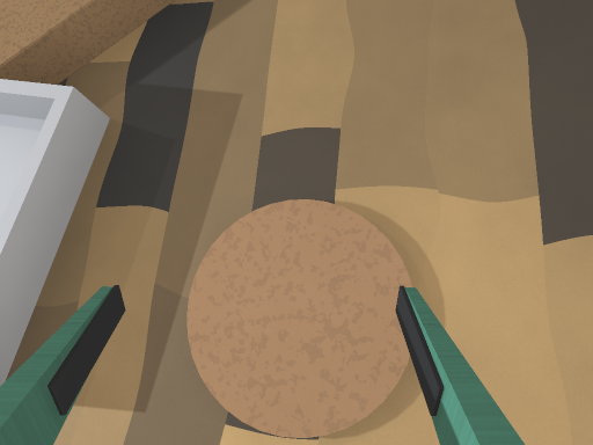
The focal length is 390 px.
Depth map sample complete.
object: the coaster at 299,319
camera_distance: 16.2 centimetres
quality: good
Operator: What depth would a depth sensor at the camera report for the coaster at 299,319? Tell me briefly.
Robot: Seen from the camera, the coaster at 299,319 lies at a depth of 16.2 centimetres.
